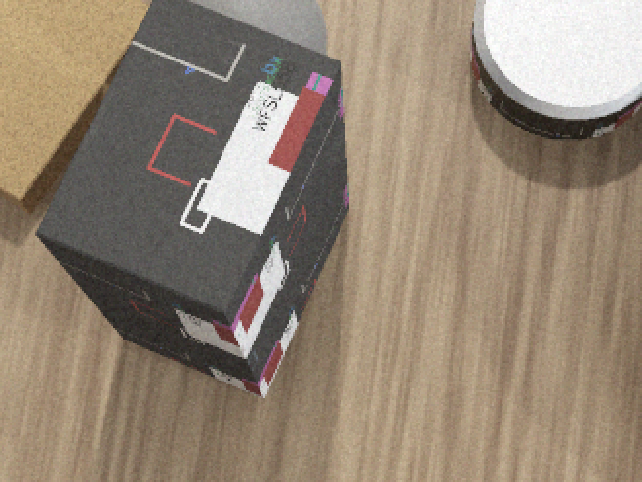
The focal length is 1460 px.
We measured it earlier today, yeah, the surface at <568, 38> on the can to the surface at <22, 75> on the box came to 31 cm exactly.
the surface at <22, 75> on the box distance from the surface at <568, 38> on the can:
31 cm
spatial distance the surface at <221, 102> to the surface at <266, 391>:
23 cm
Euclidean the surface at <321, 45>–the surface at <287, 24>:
3 cm
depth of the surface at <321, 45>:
81 cm
